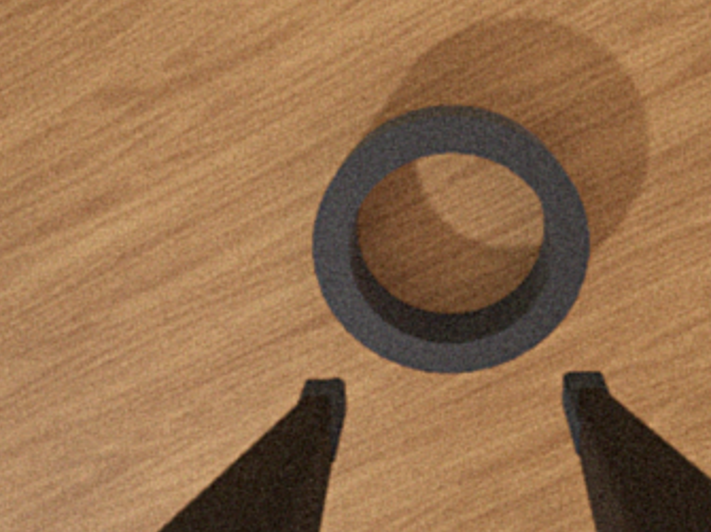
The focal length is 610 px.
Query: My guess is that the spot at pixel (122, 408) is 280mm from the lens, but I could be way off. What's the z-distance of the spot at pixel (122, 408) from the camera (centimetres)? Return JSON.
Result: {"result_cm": 30.2}
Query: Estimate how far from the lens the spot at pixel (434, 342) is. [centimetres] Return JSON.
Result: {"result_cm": 24.2}
